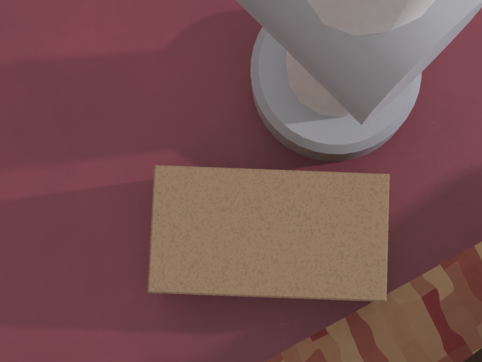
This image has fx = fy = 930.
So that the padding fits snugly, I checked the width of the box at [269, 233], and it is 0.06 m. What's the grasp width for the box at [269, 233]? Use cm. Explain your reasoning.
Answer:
True size = 6.0 cm (your figure)
There's nothing to calculate: the width is 6.0 cm.
